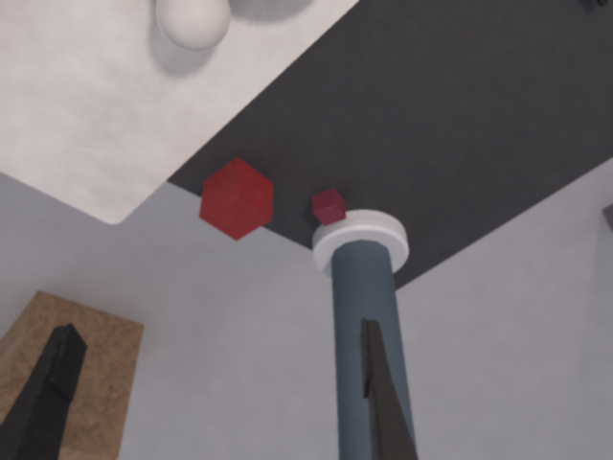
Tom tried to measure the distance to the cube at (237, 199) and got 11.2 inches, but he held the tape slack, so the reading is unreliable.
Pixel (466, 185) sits 18.8 inches from the camera.
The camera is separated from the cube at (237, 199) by 16.8 inches.
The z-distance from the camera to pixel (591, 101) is 16.2 inches.
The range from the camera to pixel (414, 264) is 22.3 inches.
